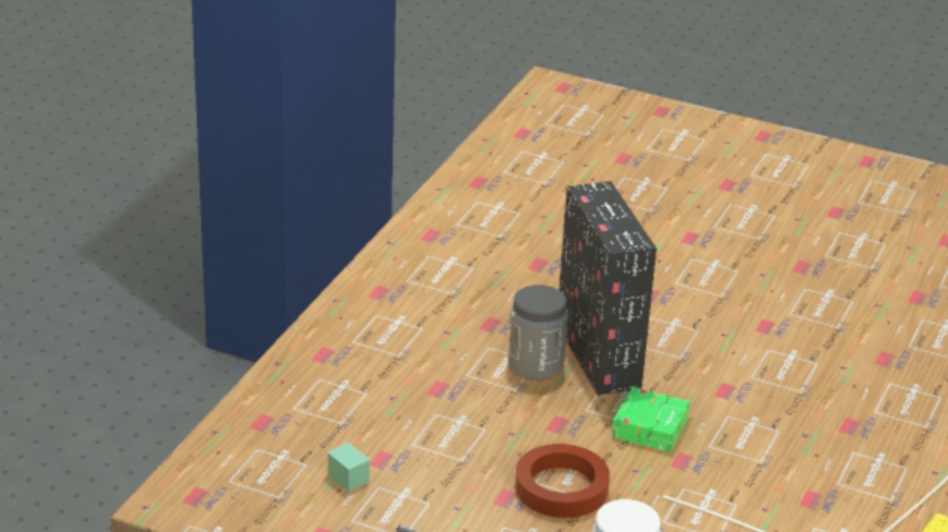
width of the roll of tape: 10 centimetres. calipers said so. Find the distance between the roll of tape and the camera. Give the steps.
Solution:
True size ~ 10.0 cm (your figure)
Edge pixels: (515, 481), (609, 481)
Size in pixels = 609 - 515 = 94 px
Focal length ~ 2180 px
Depth = focal length * true size / size in pixels = 2180 * 10.0 / 94 = 231.9 cm
